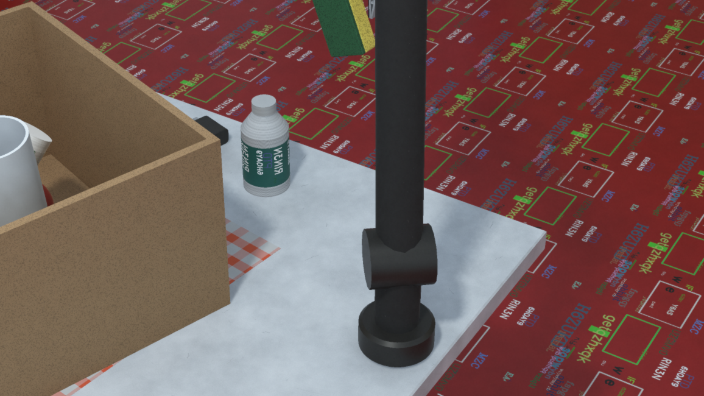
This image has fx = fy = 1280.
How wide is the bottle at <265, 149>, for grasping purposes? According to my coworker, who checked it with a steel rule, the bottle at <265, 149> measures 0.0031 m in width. I think there's been a mix-up: it looks like 0.06 m, not 0.0031 m.
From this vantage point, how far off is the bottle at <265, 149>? Close to 1.56 m.
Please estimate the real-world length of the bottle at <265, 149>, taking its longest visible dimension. 0.13 m, roughly.
